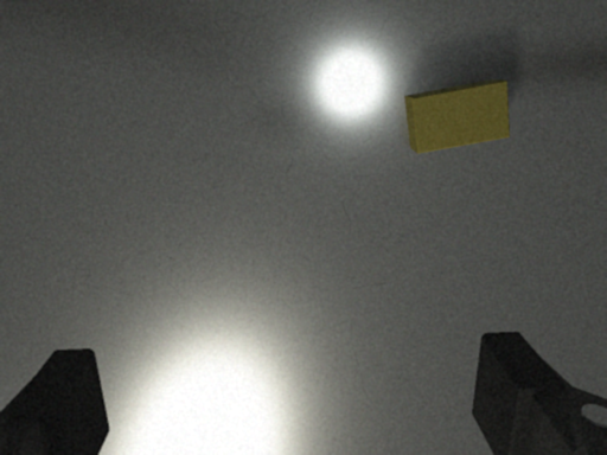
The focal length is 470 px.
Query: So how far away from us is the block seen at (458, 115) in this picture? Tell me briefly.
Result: Roughly 13.3 inches from the viewpoint.
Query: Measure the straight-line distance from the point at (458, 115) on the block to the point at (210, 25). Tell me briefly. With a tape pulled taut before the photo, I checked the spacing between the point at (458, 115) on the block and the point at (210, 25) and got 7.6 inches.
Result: I'll go with the given 7.6 inches.
